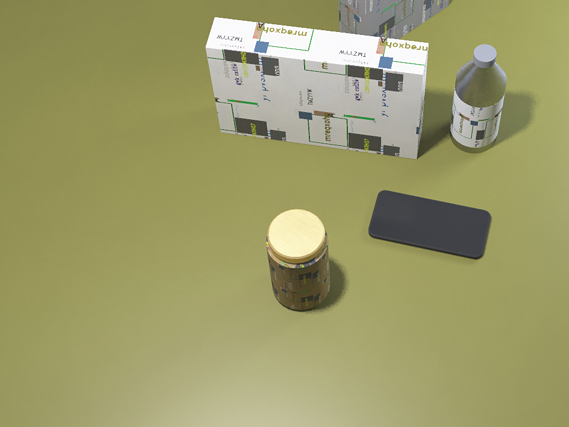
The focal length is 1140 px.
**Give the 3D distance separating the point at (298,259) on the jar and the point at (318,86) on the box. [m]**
~0.27 metres.

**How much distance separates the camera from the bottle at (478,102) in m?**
~1.54 metres.

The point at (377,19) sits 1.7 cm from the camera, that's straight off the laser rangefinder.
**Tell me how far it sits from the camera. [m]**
Roughly 1.68 metres. The 1.7 cm figure must have the wrong number or unit.

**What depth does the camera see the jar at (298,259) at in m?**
~1.41 metres.

